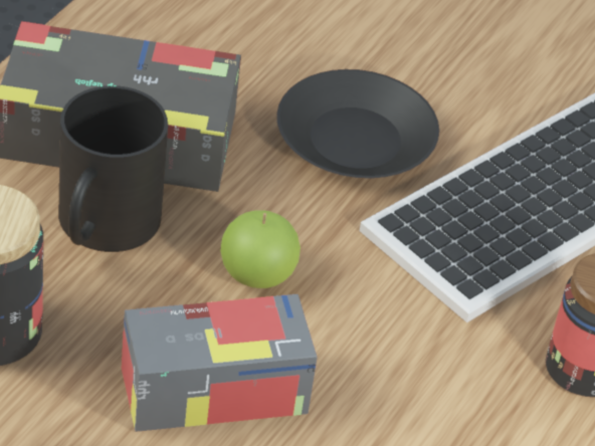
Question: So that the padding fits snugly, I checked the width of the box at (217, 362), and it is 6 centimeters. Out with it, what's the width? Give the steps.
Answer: Real size ≈ 6.0 cm (your figure)
So the width is 6.0 cm.
